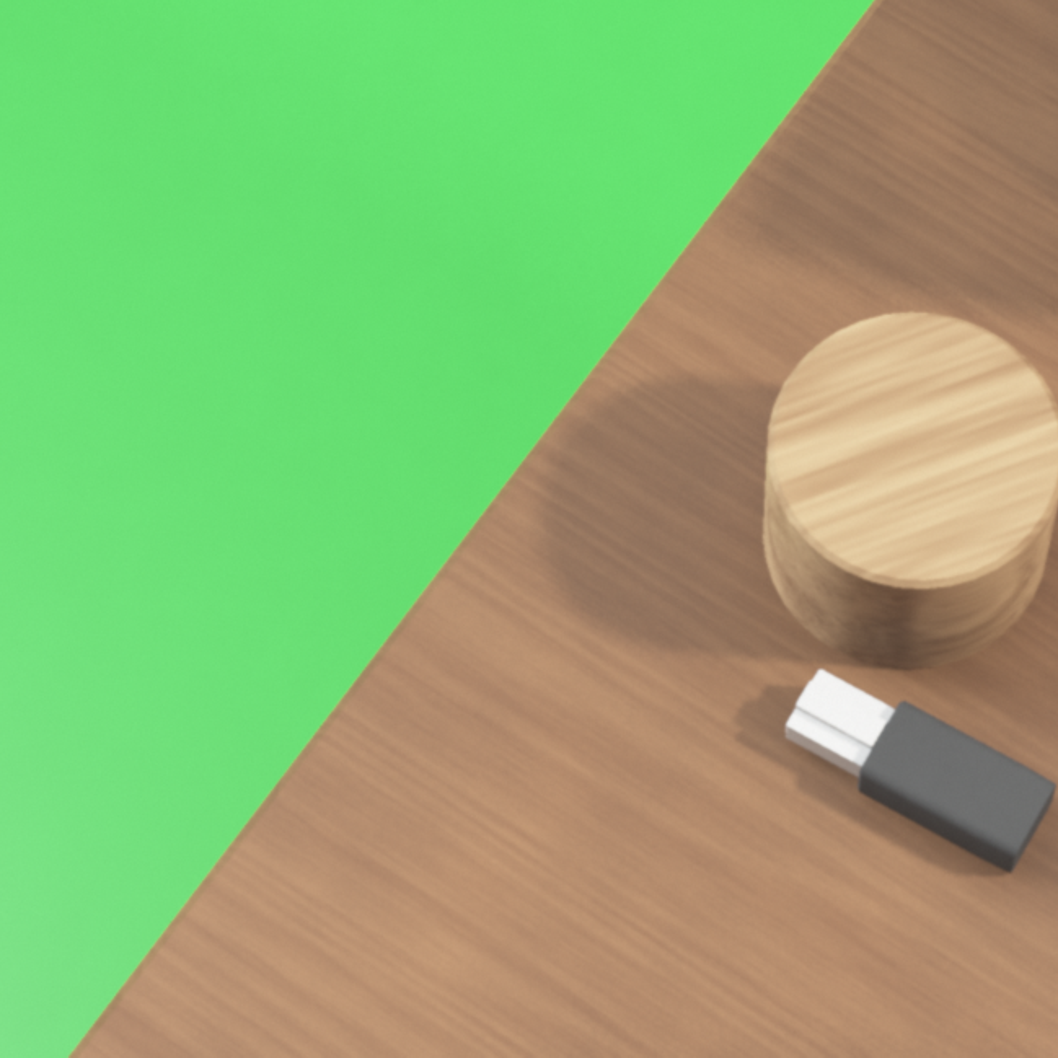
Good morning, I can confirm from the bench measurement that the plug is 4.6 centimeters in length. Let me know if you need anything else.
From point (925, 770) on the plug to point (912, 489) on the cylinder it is 4.9 centimeters.
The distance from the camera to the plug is 69.6 centimeters.
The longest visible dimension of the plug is 4.6 centimeters.
